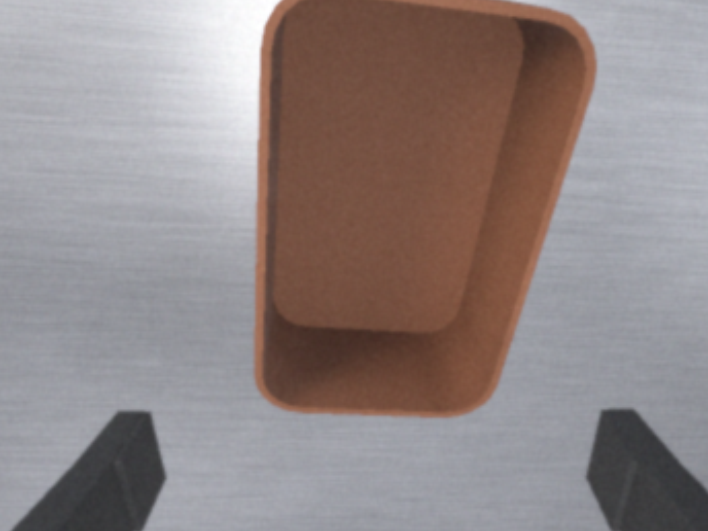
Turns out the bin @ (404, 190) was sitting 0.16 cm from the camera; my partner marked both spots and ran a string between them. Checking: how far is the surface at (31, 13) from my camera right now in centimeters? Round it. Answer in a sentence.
That's 25 cm.
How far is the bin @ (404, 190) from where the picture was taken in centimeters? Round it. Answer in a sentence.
About 29 cm, going by the photo. Is 0.16 cm a typo?
